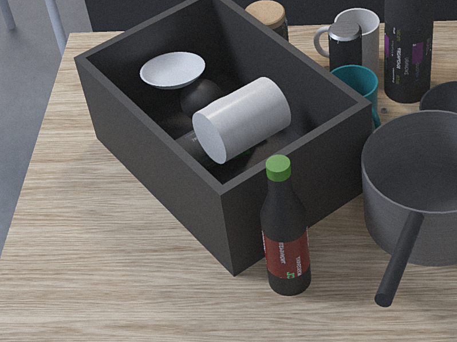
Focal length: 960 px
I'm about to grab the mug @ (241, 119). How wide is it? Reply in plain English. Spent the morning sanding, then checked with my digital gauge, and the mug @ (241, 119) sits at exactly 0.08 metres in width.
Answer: From what you told me, 0.08 metres.
